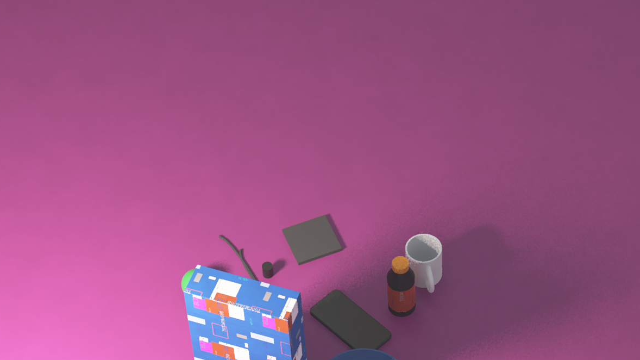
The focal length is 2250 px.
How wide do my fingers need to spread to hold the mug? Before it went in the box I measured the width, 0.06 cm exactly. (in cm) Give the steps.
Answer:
0.06 cm can't be right, so I'll go by the picture.
Distance ≈ 405.0 cm
Edge pixels: (409, 263), (441, 263)
Size in the image = 441 − 409 = 32 px
True size = distance × size in the image / focal length = 405.0 × 32 / 2250 = 5.8 cm
